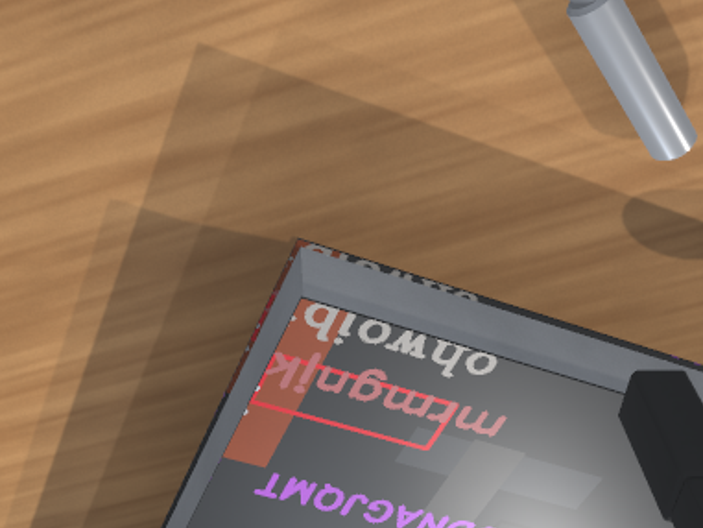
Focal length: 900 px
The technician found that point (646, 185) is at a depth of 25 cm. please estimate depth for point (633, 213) 25.5 cm
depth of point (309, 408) 25 cm
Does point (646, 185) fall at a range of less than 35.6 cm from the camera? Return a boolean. True
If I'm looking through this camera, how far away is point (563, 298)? 27 cm
